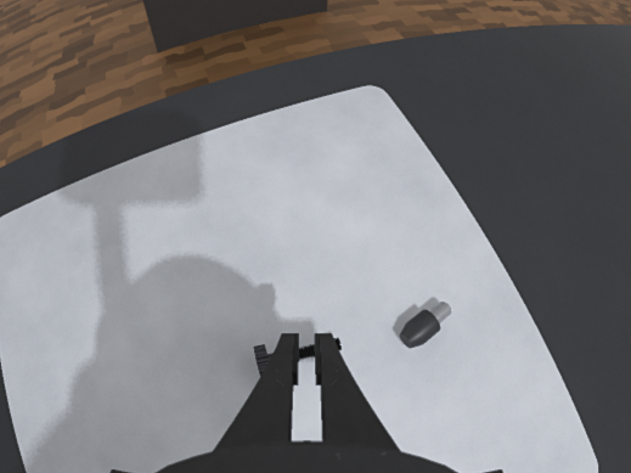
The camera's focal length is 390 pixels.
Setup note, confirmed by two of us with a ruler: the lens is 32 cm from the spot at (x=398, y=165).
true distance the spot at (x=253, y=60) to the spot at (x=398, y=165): 161.3 cm
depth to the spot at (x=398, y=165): 32 cm
